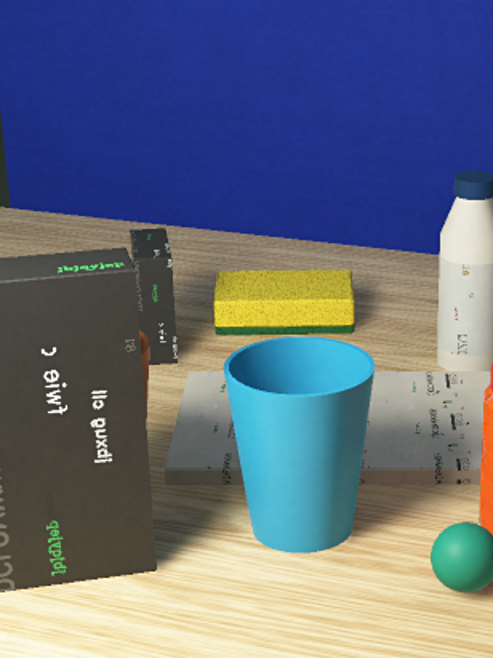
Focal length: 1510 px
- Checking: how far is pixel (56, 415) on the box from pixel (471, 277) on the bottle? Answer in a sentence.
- My estimate is 15 inches.
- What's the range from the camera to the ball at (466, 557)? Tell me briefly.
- Somewhere near 32 inches.
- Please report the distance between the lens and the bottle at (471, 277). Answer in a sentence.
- It's about 43 inches away.
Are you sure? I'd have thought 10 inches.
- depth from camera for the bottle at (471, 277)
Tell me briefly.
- About 43 inches from the camera.
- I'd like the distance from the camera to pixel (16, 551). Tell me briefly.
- Looks like 34 inches.
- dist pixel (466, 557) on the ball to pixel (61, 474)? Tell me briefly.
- Around 9 inches, point to point.
